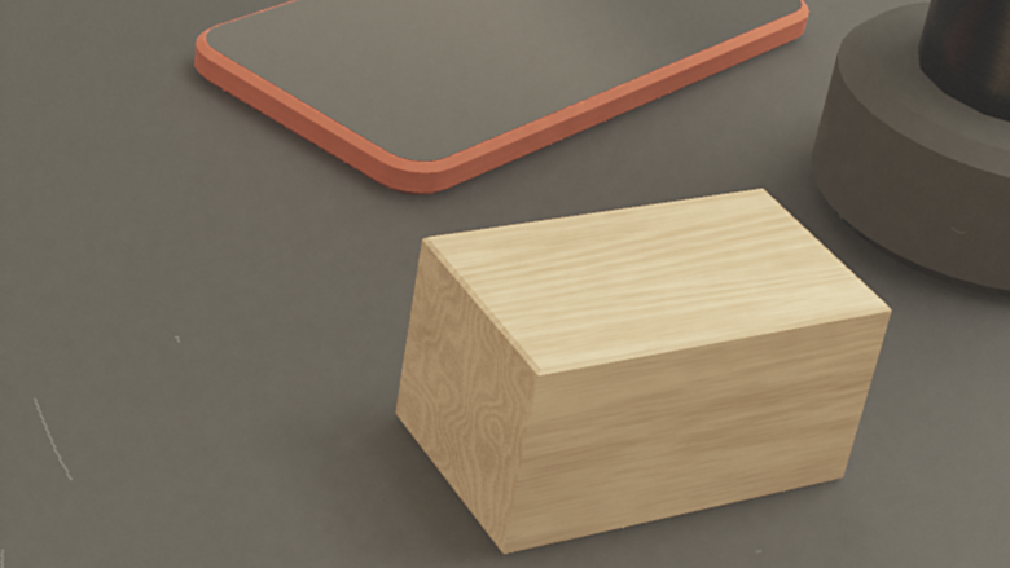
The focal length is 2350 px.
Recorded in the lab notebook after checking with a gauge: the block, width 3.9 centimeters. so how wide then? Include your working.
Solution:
Physical size = 3.9 cm (from the question)
So the width is 3.9 cm.
